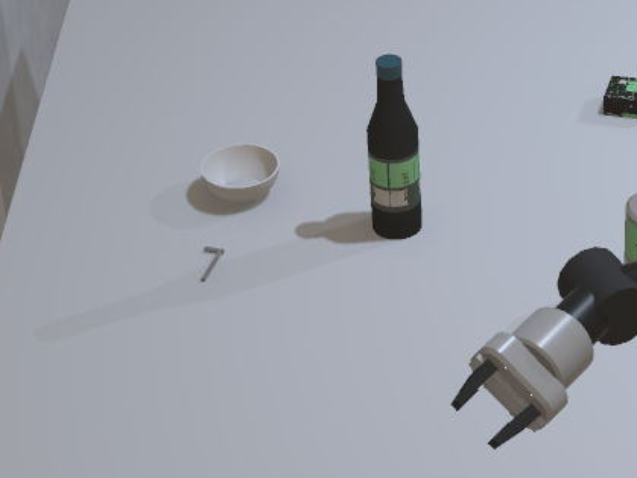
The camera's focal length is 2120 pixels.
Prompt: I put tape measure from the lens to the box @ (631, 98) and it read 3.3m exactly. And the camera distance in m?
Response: 3.3

